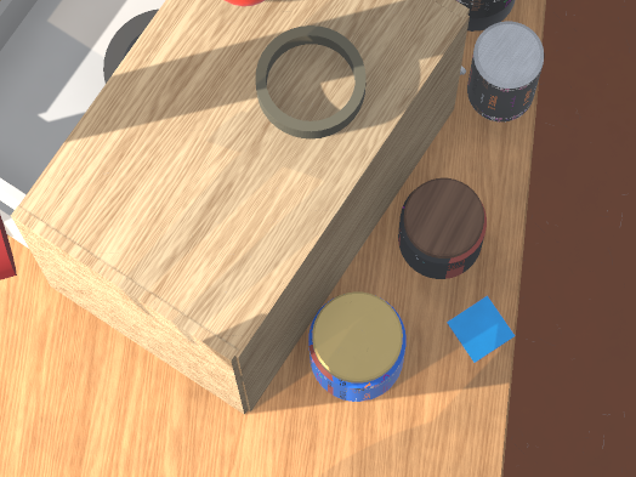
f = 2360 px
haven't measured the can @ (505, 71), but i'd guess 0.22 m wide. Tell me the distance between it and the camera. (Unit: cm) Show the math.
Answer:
True size ≈ 6.3 cm
Edge pixels: (472, 63), (538, 80)
Apparent size = sqrt((538 - 472)^2 + (80 - 63)^2) = 68 px
Distance = focal length * true size / apparent size = 2360 * 6.3 / 68 = 218.6 cm
